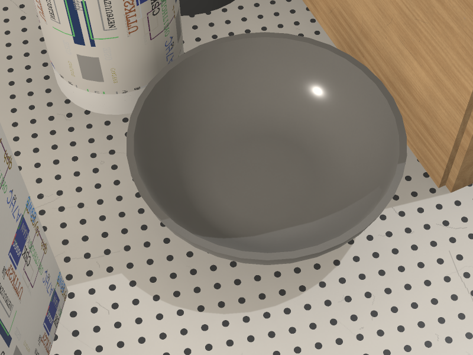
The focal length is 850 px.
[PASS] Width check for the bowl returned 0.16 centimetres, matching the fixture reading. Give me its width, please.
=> That 0.16 centimetres doesn't fit this picture. I'd estimate 11.2 centimetres.
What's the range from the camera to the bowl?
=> Maybe 37.5 centimetres.
